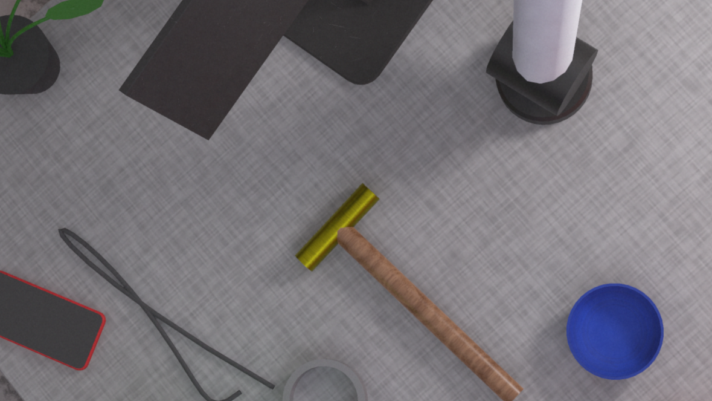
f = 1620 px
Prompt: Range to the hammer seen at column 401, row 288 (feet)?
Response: 5.8

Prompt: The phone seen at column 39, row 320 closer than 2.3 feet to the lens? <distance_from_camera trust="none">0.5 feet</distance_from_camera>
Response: No

